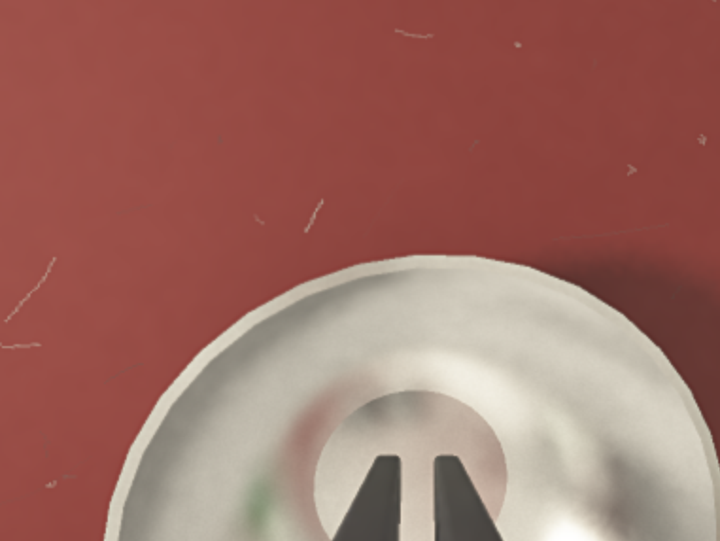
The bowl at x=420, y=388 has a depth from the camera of 20 cm.
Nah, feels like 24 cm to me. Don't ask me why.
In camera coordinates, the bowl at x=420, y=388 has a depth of 20 cm.
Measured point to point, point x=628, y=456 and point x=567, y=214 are 8 cm apart.
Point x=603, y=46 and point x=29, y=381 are 20 cm apart.
